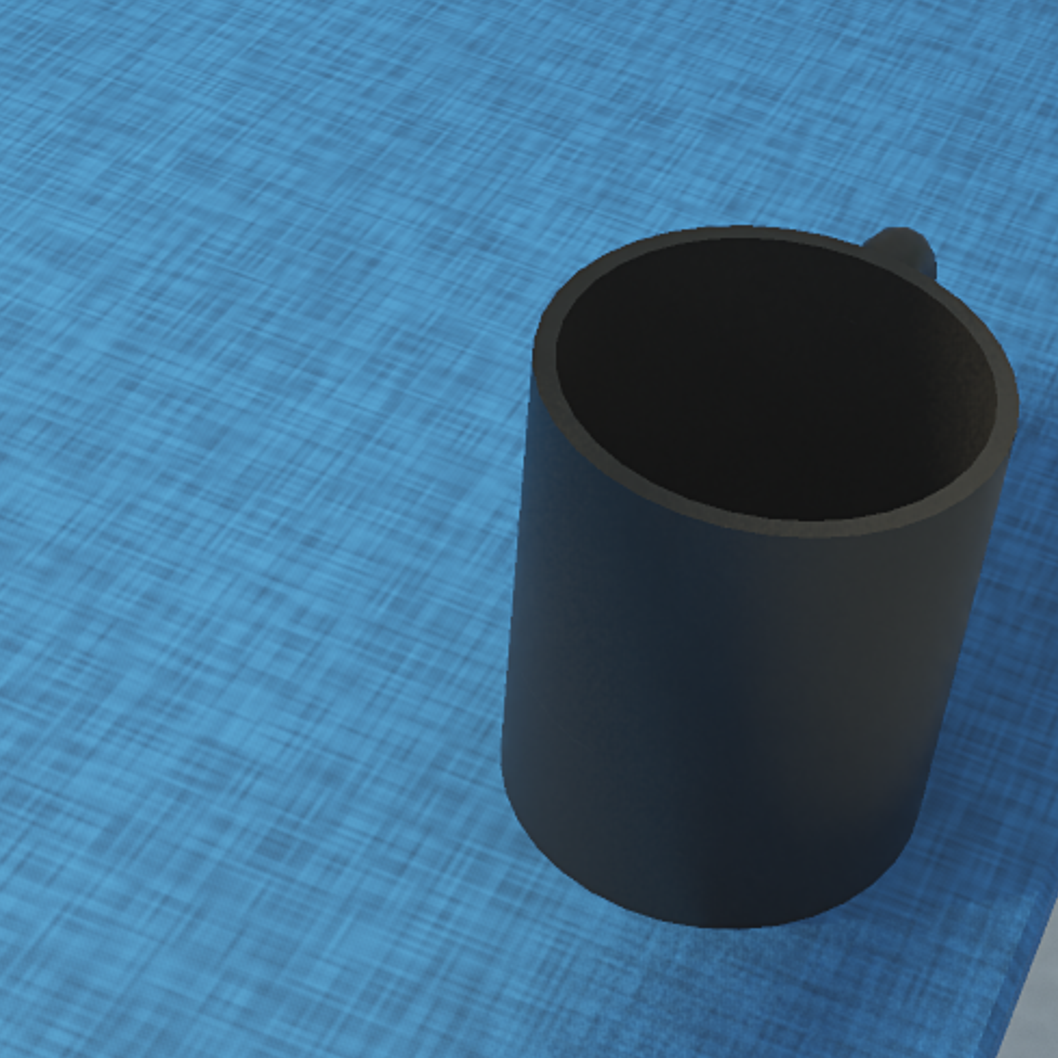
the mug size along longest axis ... 10cm
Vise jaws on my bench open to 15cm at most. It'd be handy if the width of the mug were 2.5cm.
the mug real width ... 6.2cm
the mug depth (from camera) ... 32.1cm
